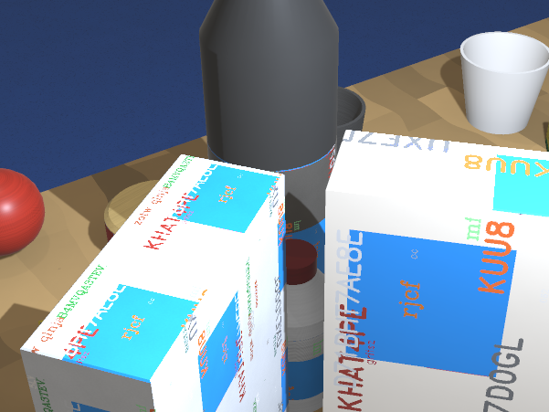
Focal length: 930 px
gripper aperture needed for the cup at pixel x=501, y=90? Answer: about 3 in
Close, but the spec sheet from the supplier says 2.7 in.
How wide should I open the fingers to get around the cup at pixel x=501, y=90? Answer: 2.7 in
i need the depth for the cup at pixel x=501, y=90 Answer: about 31.6 in
